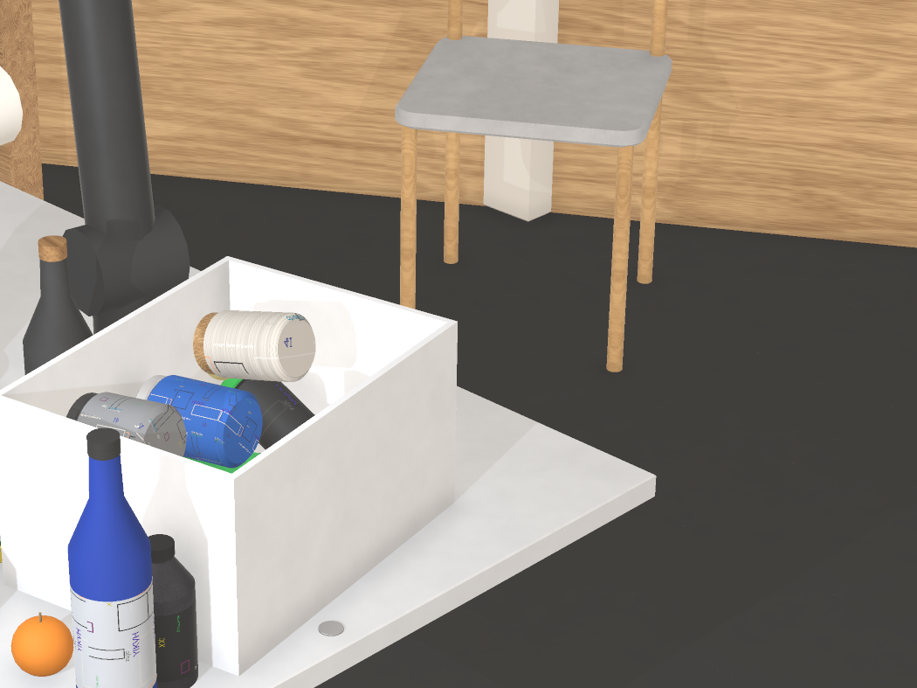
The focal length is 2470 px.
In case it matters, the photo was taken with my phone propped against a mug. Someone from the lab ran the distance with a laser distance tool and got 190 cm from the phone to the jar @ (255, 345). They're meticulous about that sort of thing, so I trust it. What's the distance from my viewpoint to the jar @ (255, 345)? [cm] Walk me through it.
Depth = 190.0 cm (given)
So the depth is 190.0 cm.
